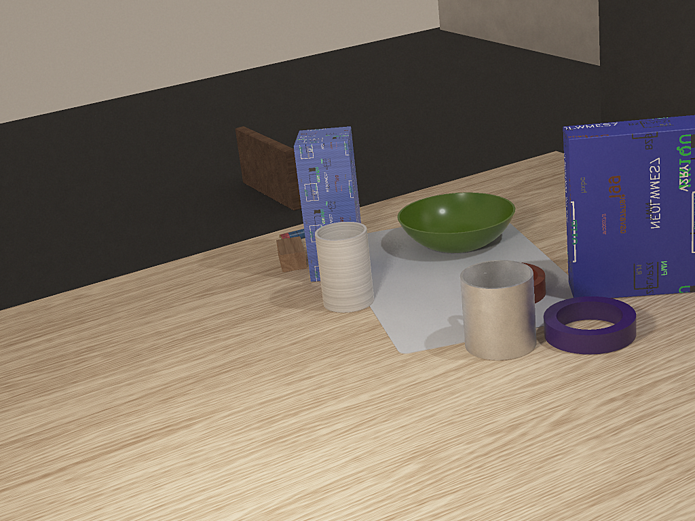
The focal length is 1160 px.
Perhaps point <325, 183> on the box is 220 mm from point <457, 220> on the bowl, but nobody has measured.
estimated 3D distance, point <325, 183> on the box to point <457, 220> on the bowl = 265 mm
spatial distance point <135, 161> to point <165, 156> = 125 mm
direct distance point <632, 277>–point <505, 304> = 222 mm
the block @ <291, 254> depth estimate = 1630 mm
